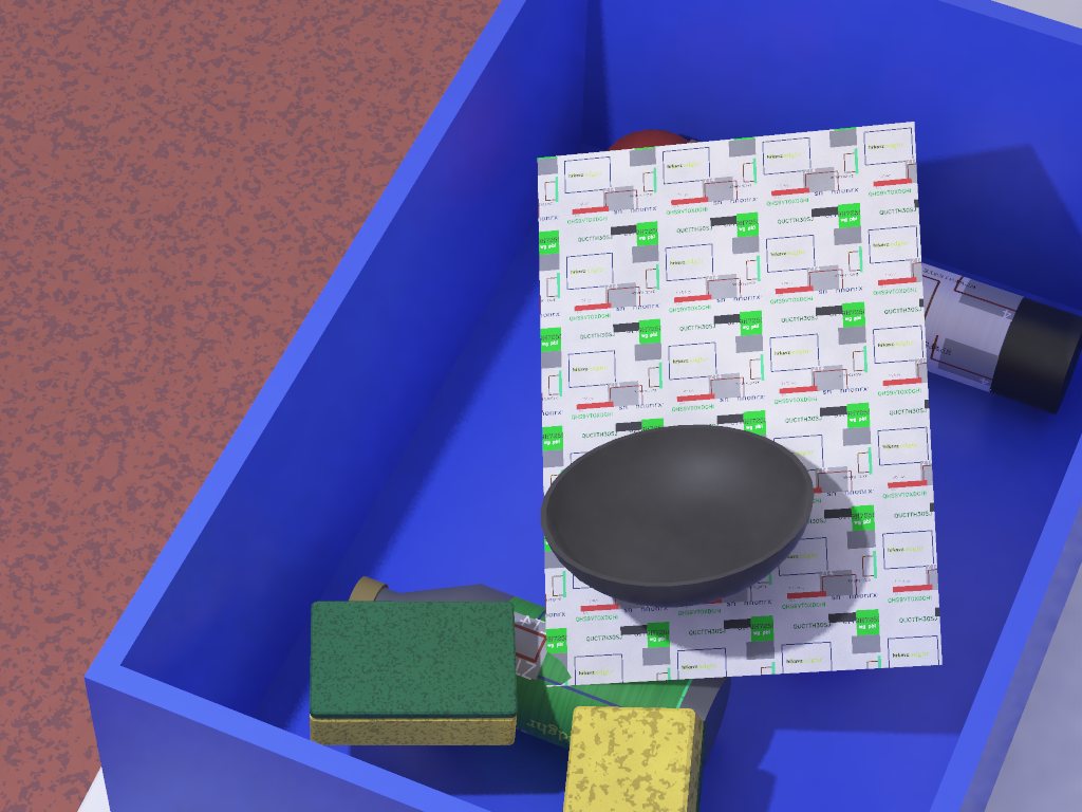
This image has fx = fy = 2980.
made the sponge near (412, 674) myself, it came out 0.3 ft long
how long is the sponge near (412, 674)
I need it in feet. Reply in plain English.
0.3 ft.
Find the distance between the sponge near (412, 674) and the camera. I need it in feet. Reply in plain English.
The depth is 4.4 ft.
